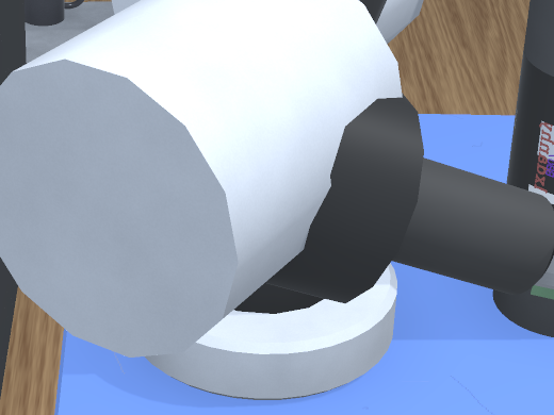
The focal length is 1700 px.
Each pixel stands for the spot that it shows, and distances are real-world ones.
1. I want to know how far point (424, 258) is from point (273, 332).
21.8cm.
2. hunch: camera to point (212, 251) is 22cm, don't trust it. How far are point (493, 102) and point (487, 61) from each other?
14.9cm.
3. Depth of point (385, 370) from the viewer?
87.8cm.
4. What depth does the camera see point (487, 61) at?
271.1cm.
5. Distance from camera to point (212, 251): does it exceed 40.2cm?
Yes.
